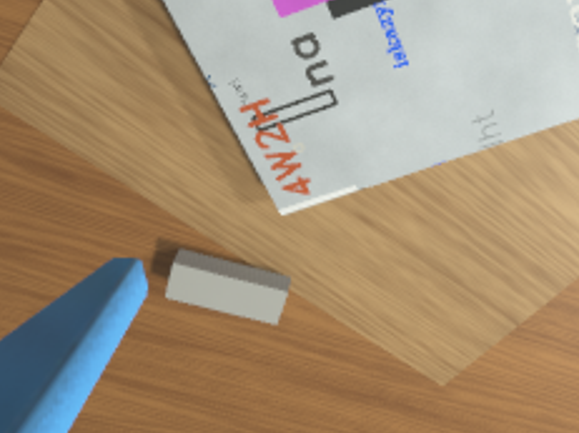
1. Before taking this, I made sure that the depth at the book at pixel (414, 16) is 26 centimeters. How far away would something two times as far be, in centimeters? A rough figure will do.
52
